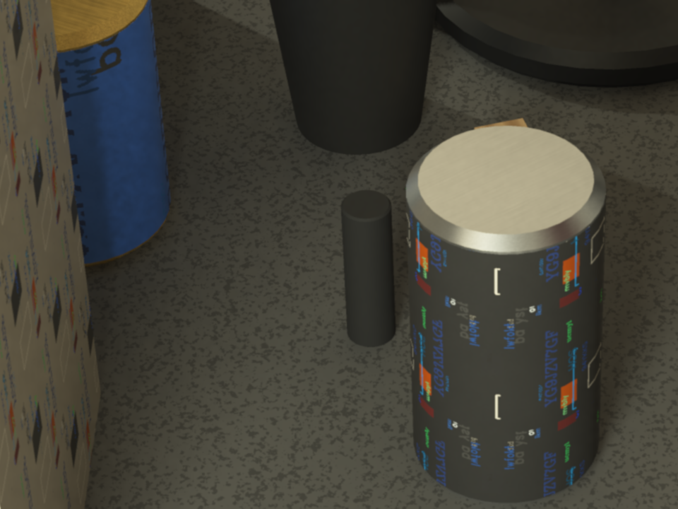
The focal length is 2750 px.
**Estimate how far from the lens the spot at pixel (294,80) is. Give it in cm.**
111 cm

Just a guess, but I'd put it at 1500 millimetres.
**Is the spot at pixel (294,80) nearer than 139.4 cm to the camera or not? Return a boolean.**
True

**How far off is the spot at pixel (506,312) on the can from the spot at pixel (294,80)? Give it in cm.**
23.8 cm

